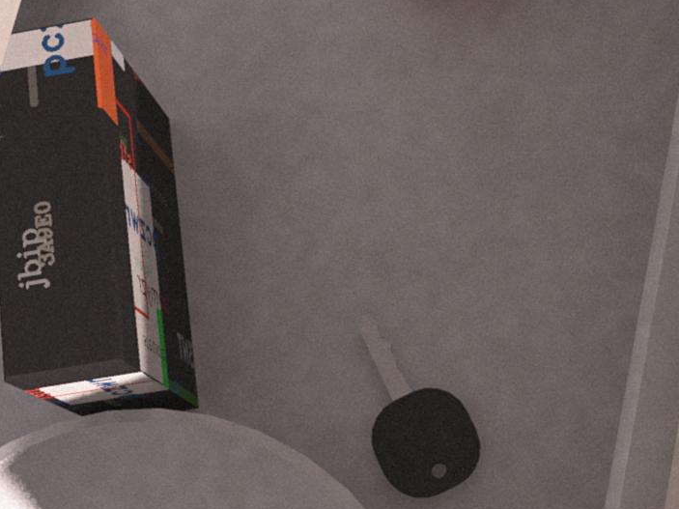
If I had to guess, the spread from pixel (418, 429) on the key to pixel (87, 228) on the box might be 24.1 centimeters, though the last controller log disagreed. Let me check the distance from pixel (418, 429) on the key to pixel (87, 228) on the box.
10.2 centimeters.

